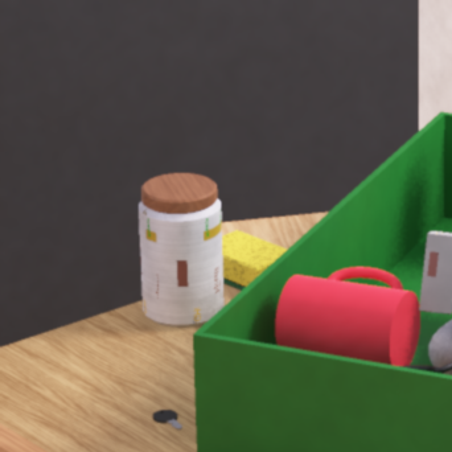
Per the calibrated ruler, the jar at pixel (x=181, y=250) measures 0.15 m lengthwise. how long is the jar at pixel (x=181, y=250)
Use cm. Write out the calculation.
Actual span = 15.0 cm (given)
So the length is 15.0 cm.
